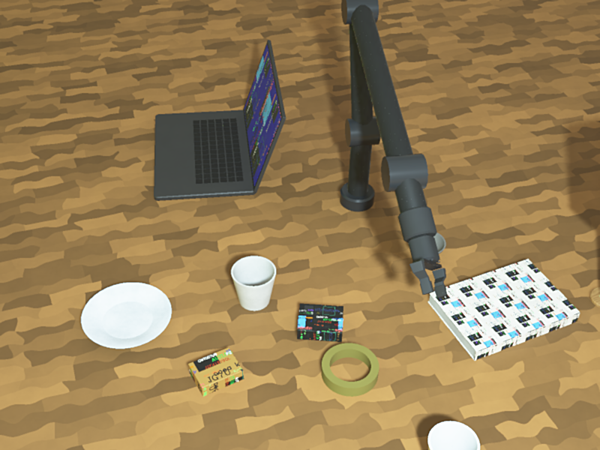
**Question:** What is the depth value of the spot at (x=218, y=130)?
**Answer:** 2.06 m

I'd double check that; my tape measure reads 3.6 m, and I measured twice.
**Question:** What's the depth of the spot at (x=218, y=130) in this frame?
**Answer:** 3.6 m

